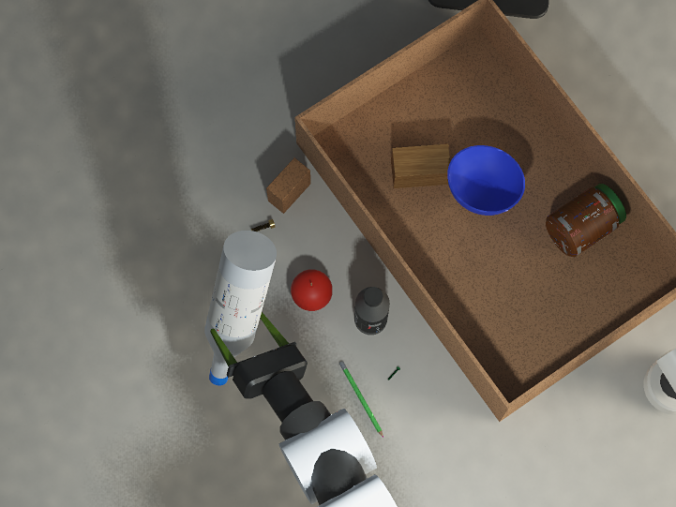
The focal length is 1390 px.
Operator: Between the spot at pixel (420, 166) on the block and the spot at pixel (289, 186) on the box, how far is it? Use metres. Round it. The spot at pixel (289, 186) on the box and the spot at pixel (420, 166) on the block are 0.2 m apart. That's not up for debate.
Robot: 0.2 m
